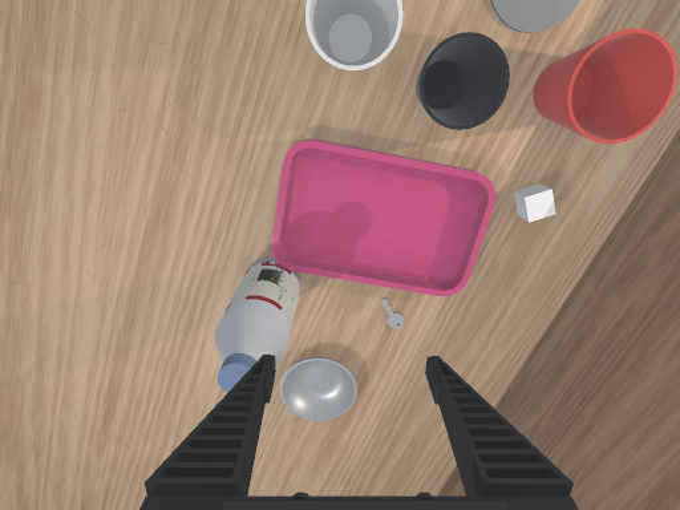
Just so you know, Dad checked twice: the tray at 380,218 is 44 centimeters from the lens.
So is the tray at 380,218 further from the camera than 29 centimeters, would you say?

yes

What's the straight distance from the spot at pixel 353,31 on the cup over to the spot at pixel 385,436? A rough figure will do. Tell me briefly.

49 centimeters

